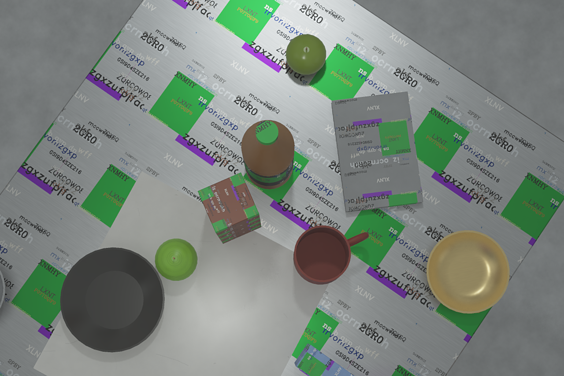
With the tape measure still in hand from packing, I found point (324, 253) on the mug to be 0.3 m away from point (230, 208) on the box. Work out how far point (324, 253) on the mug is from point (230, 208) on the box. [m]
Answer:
0.3 m
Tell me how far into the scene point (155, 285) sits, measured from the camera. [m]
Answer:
About 2.07 m
